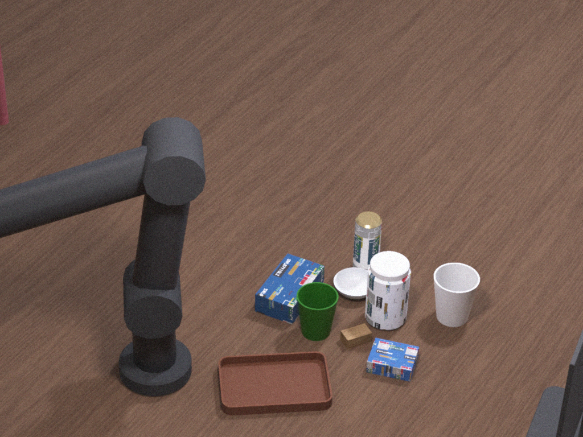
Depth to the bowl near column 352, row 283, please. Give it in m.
3.09 meters
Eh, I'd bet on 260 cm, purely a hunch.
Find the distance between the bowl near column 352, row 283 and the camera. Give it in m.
3.09 meters
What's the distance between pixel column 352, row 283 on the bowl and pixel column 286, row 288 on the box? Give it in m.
0.15 meters
